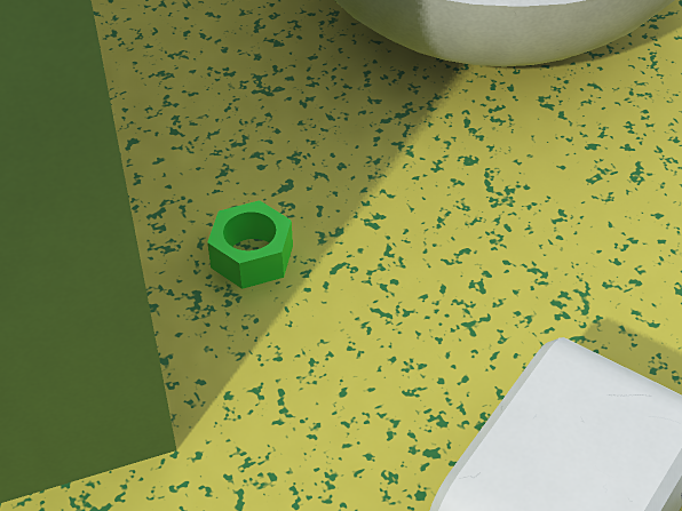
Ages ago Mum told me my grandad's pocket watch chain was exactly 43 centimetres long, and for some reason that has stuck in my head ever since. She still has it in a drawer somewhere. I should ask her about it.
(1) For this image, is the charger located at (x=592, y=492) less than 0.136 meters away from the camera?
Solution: no
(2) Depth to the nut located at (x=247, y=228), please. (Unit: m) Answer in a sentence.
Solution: In camera coordinates, the nut located at (x=247, y=228) has a depth of 0.229 meters.
